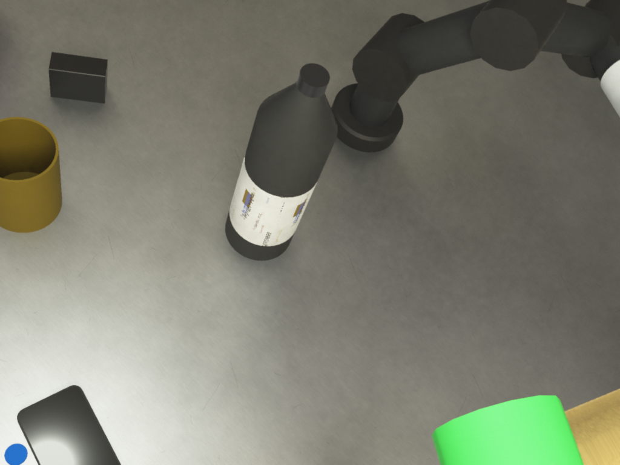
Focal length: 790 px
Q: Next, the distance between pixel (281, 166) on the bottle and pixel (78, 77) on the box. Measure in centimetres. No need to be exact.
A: Just about 36 centimeters.
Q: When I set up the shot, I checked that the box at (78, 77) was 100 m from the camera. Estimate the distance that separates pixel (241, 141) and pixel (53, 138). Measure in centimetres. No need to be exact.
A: Just about 28 centimeters.
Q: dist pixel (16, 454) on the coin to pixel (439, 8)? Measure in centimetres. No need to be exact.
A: Somewhere around 94 centimeters.
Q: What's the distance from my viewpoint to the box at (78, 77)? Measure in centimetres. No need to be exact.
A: That 100 m doesn't fit this picture. I'd estimate 102 centimeters.
